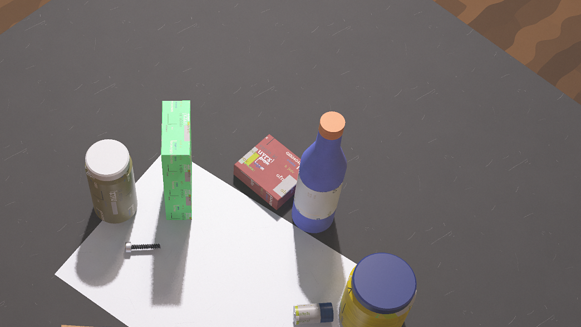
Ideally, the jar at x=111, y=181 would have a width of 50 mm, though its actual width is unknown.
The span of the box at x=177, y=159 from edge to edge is 38 mm.
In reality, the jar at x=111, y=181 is 61 mm wide.
